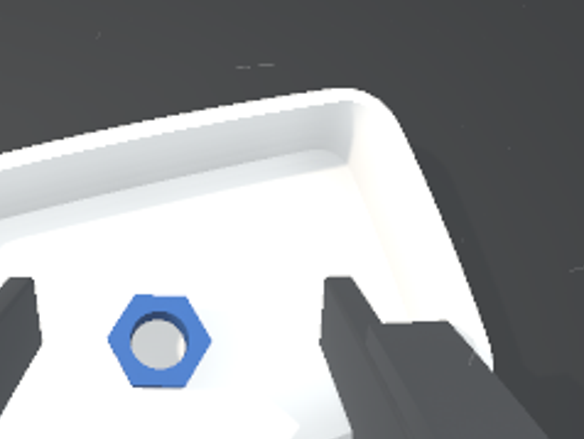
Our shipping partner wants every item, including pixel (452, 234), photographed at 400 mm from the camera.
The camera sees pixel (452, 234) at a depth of 300 mm.
